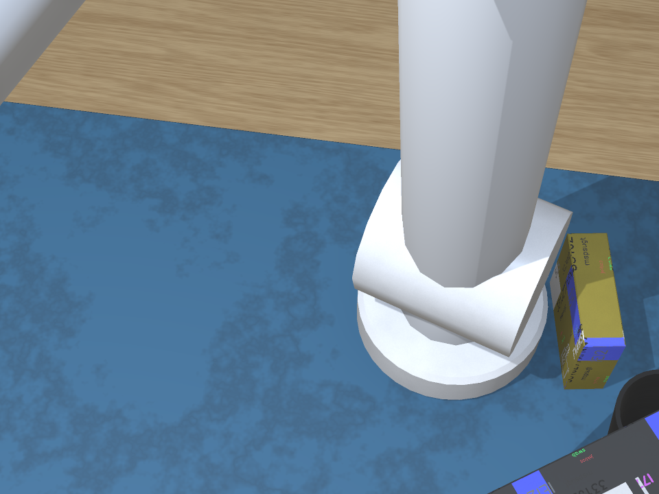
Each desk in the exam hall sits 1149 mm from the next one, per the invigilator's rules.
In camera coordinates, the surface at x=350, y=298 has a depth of 850 mm.
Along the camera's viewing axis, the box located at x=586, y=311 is 762 mm out.
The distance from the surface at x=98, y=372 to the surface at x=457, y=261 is 297 mm.
